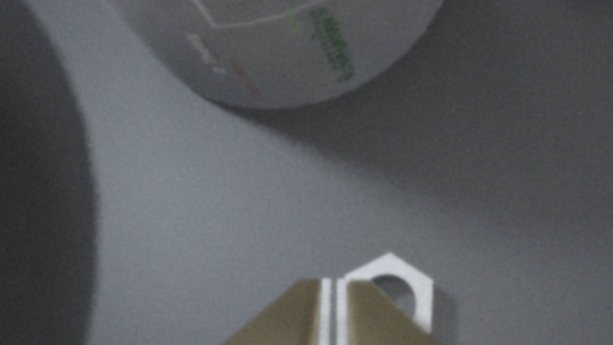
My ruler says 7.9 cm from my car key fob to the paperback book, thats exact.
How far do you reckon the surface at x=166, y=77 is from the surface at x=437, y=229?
Approx. 7 cm
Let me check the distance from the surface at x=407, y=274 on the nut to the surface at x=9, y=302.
Approx. 8.6 cm
